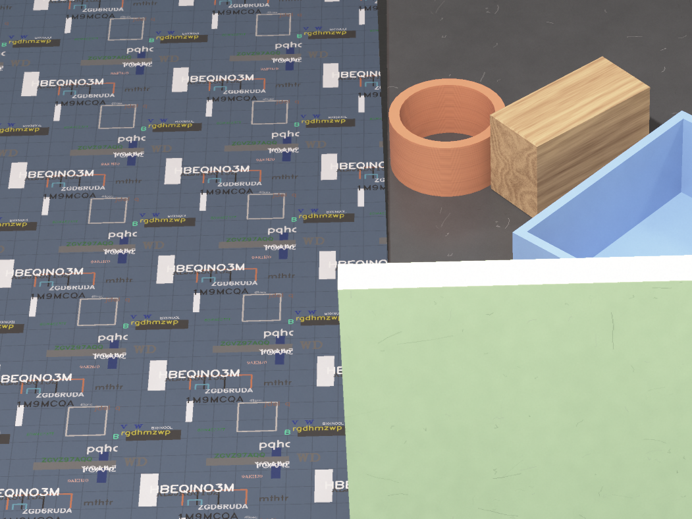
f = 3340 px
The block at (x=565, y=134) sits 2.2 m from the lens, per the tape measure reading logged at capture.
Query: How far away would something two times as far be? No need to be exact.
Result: 4.4 m
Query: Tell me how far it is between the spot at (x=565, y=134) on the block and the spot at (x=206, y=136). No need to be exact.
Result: 1 m
